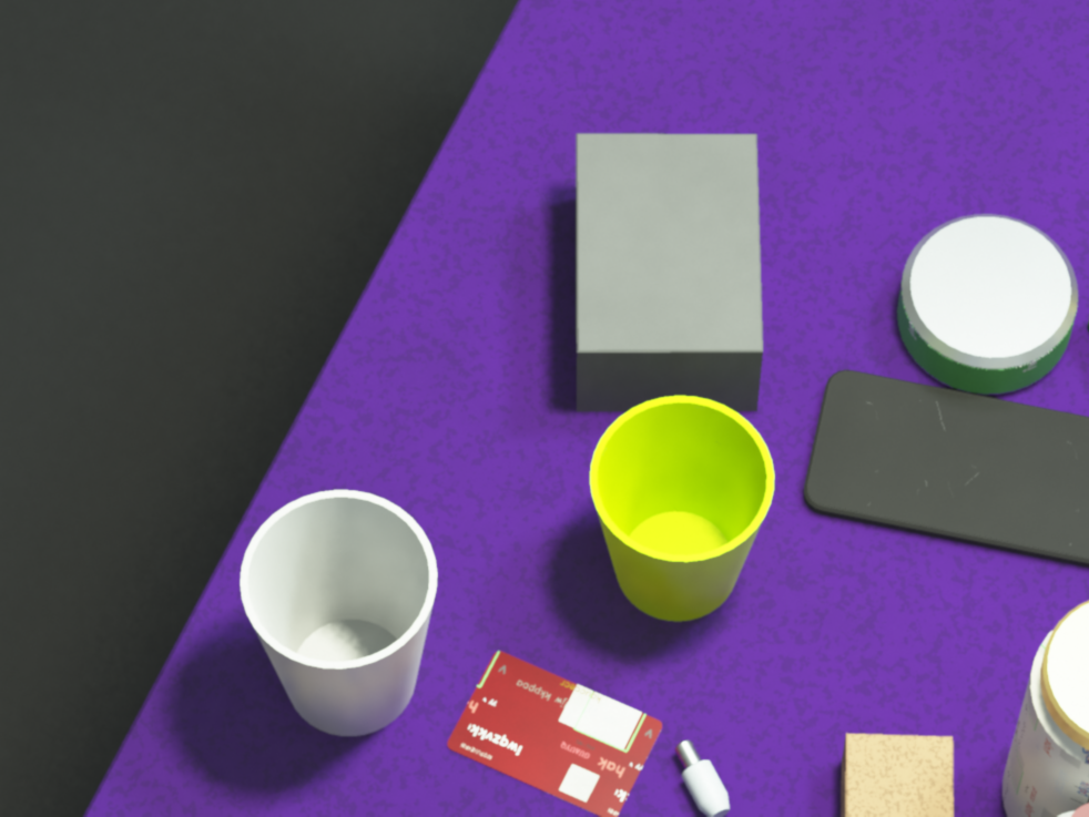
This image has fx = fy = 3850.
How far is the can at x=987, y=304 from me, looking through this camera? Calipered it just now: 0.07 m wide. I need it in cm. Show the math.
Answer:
Real size: about 7.0 cm (as stated)
Edges: (901, 283), (1073, 325)
Apparent size = sqrt((1073 - 901)^2 + (325 - 283)^2) = 177 px
Distance = focal length * real size / apparent size = 3850 * 7.0 / 177 = 152.3 cm
